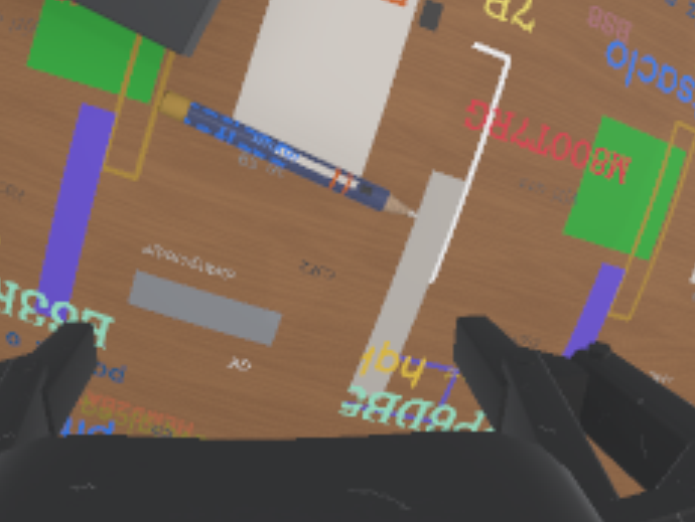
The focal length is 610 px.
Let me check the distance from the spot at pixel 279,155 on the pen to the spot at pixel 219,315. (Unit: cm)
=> About 8 cm.
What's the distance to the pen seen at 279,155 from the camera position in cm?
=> About 24.1 cm.
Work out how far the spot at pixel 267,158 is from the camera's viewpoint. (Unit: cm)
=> About 24.2 cm.
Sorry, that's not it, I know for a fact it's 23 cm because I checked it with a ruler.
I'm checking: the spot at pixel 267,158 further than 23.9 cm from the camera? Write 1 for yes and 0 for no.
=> 0
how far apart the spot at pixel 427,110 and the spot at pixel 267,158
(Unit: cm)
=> About 6.8 cm.
